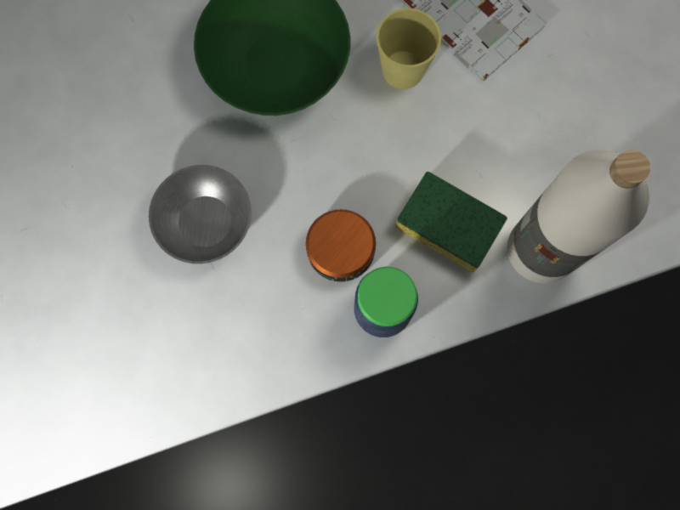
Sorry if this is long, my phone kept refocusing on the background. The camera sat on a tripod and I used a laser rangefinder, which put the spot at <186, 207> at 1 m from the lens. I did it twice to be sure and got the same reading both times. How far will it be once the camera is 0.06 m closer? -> 0.94 m.
